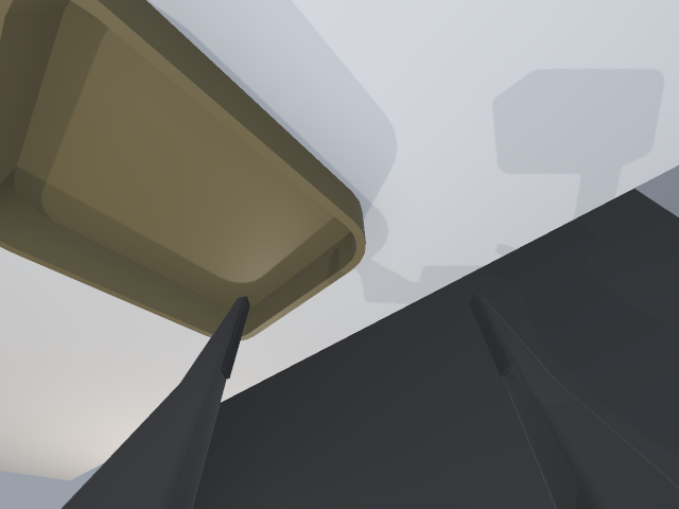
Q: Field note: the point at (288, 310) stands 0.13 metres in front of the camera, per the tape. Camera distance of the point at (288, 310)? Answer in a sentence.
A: The camera is 0.13 metres from the point at (288, 310).
